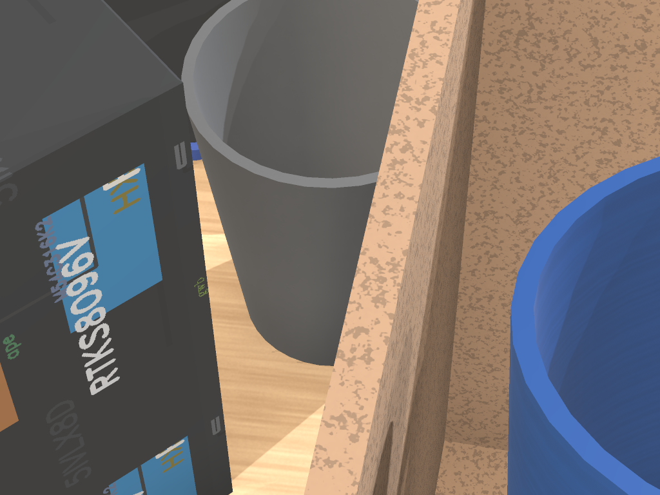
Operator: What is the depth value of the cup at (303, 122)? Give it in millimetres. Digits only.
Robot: 450
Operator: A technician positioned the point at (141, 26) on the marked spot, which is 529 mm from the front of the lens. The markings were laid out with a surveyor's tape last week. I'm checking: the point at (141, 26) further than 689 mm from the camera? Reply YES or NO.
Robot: NO.
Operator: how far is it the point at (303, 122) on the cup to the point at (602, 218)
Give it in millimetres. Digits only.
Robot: 230
